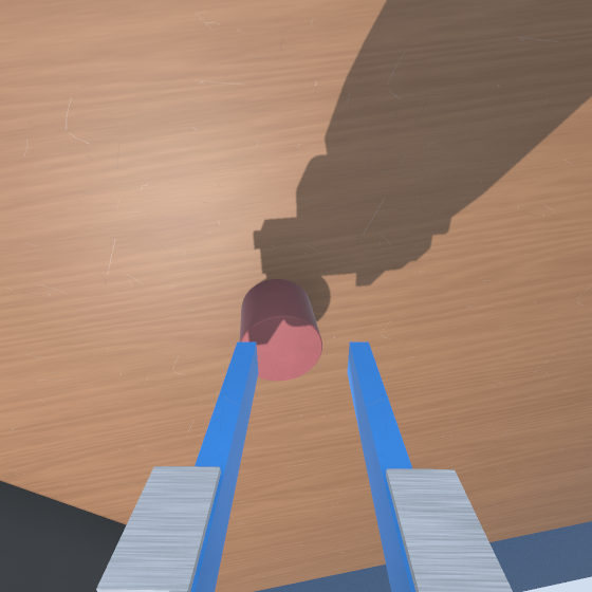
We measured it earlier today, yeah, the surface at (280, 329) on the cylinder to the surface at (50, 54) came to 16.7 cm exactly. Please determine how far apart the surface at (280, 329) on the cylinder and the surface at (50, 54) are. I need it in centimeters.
16.7 cm
